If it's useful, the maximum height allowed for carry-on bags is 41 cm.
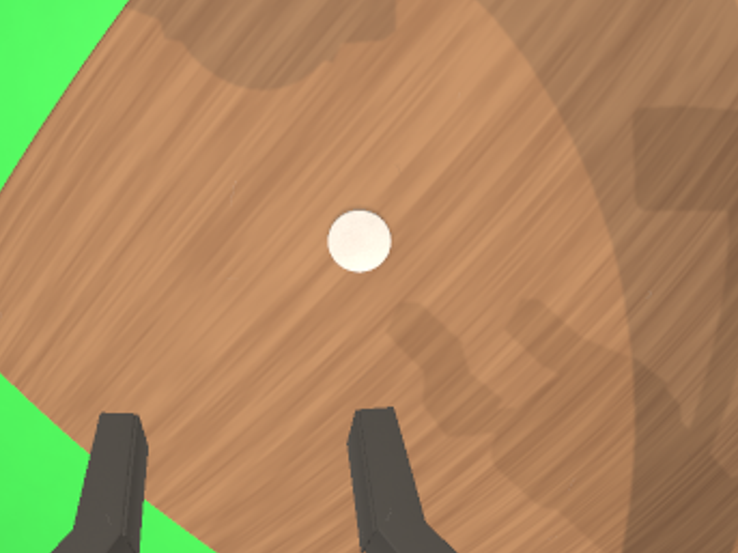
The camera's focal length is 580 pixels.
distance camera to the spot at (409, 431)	26.5 cm.
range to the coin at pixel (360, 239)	23.5 cm.
